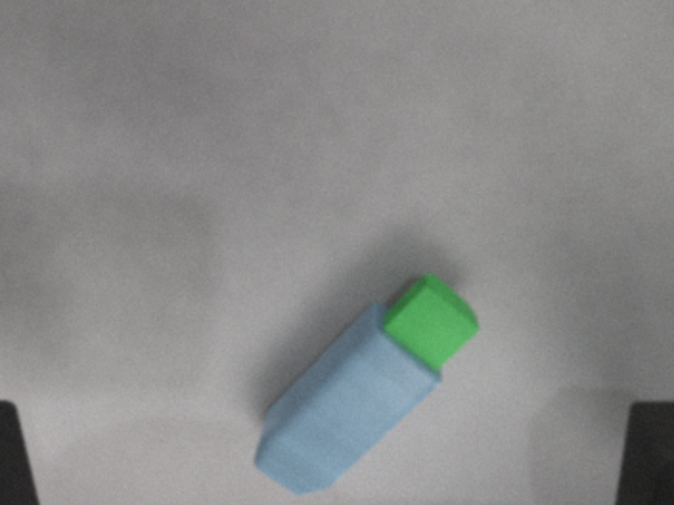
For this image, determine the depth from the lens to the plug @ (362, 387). 14.6 centimetres
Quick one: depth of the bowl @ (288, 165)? 14.7 centimetres
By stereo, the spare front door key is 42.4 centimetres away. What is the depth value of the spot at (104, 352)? 16.3 centimetres
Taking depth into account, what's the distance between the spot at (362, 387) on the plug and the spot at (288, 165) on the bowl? 4.1 centimetres
